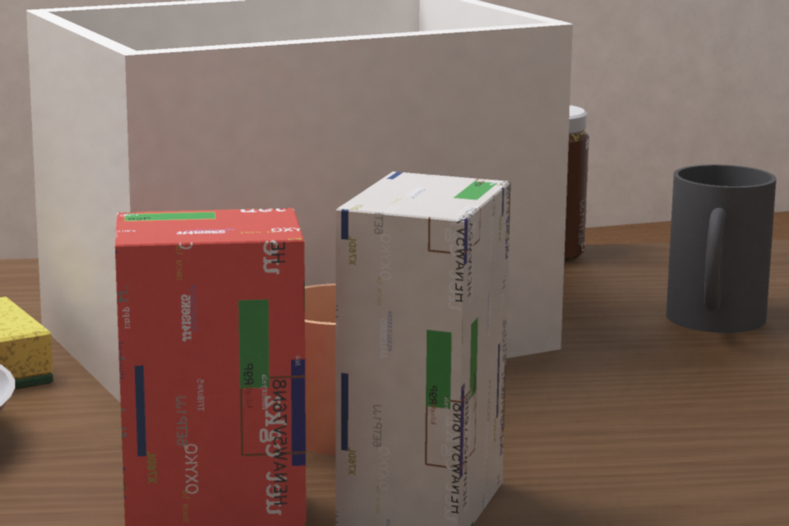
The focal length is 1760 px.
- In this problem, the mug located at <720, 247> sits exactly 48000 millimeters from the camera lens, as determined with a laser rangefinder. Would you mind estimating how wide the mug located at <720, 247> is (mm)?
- 69 millimeters
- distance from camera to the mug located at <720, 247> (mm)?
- It looks closer to 1178 millimeters, so I'd double-check that 48000 millimeters.
